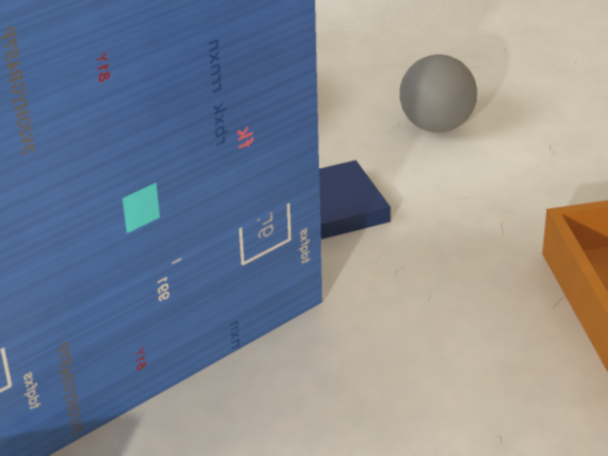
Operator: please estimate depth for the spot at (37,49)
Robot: Along the camera's viewing axis, the spot at (37,49) is 48.4 centimetres out.
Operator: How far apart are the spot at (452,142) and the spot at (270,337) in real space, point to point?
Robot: Going straight from the spot at (452,142) to the spot at (270,337) covers 18.6 centimetres.
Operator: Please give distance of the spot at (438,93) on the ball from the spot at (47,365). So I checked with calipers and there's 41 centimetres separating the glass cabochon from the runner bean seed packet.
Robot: The straight-line distance between the spot at (438,93) on the ball and the spot at (47,365) is 28.5 centimetres.
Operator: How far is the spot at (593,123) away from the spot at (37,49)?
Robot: In the real scene, the spot at (593,123) and the spot at (37,49) are separated by 38.8 centimetres, point to point.
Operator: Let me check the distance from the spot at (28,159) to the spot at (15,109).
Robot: The vector from the spot at (28,159) to the spot at (15,109) has a length of 2.2 centimetres.
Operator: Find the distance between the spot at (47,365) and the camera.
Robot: The spot at (47,365) has a depth from the camera of 55.7 centimetres.
